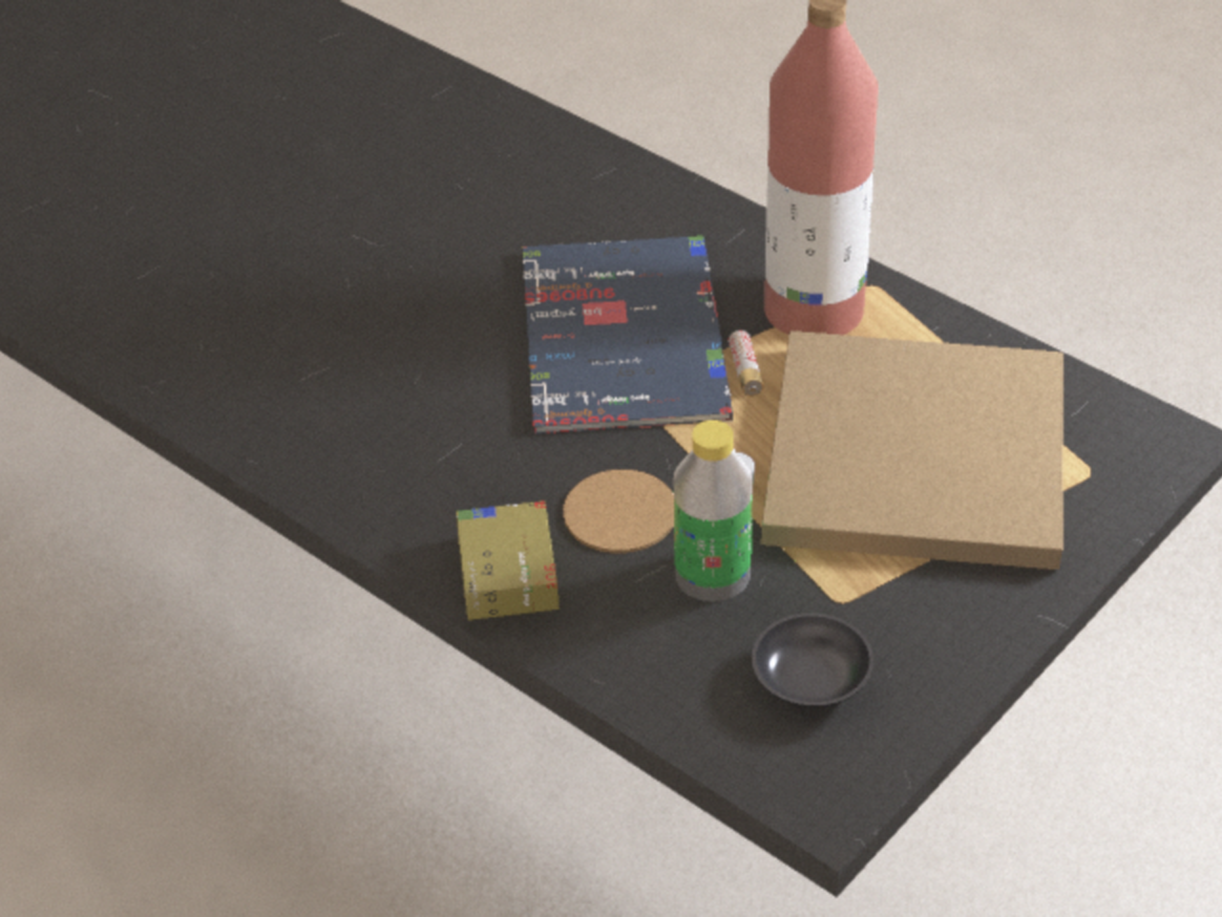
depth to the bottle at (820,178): 174 cm.
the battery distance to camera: 181 cm.
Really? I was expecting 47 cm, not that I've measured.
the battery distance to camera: 181 cm.
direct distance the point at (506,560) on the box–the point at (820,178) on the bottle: 41 cm.
